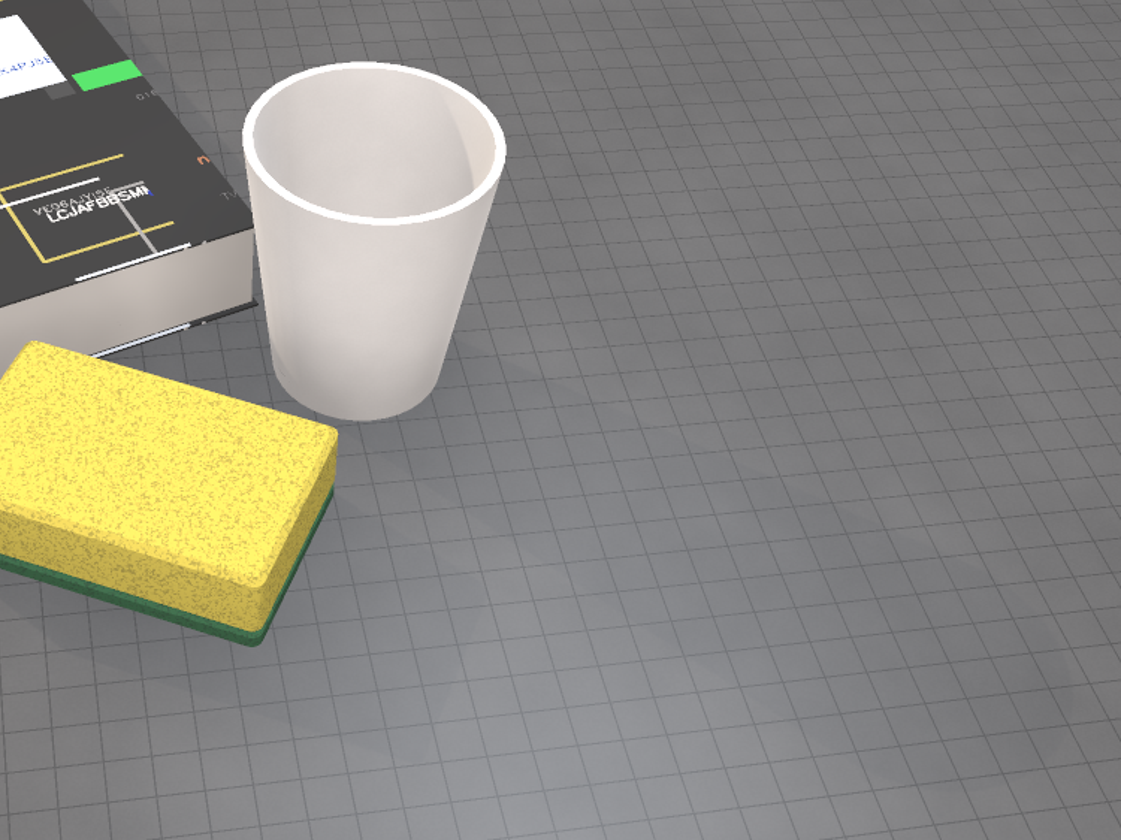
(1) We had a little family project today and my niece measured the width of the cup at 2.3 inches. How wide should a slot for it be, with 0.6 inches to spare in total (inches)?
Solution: 2.9 inches
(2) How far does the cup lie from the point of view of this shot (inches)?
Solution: ~19.8 inches
